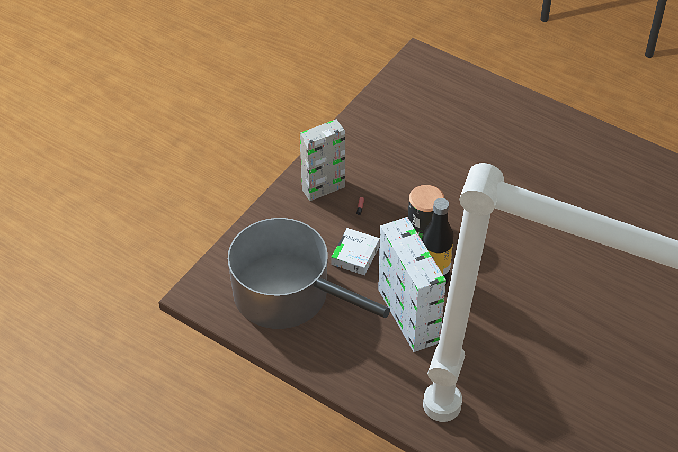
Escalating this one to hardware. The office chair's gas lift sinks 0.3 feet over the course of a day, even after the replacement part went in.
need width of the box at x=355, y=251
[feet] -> 0.3 feet
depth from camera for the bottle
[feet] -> 8.2 feet
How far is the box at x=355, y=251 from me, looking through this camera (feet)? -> 8.7 feet
